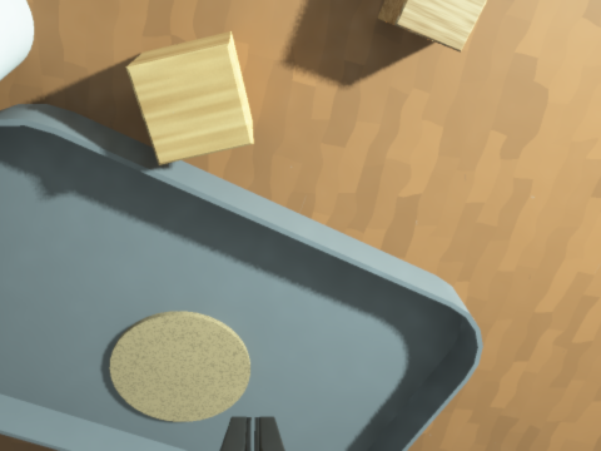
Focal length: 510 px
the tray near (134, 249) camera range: 10.9 in
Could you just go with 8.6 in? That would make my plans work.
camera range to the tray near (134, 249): 10.9 in
